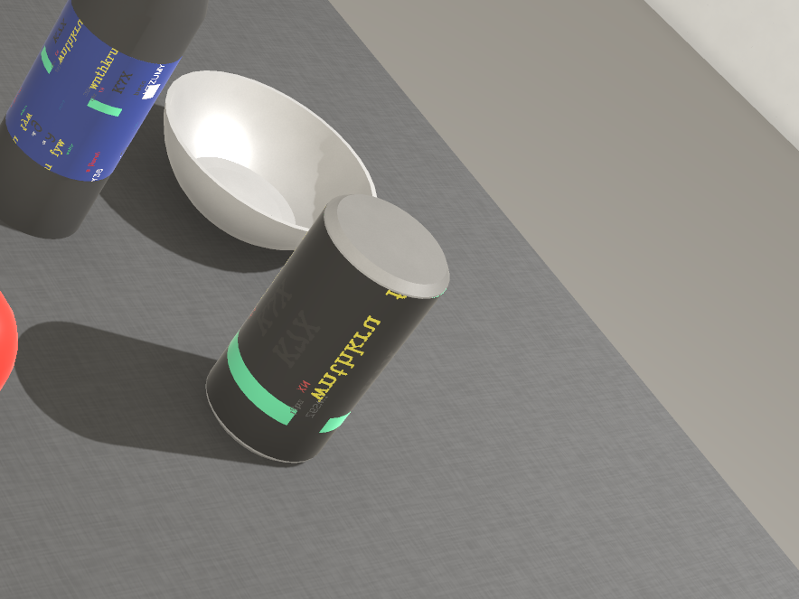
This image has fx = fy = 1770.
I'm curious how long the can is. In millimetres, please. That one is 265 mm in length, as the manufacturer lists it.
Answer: 265 mm
